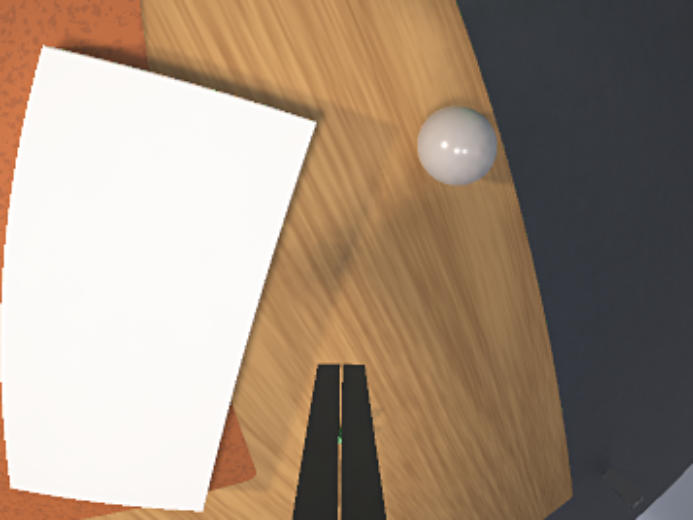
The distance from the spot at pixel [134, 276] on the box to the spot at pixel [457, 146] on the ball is 6.5 inches.
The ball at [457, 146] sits 8.8 inches from the camera.
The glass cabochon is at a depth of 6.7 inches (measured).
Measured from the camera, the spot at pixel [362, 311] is 11.3 inches away.
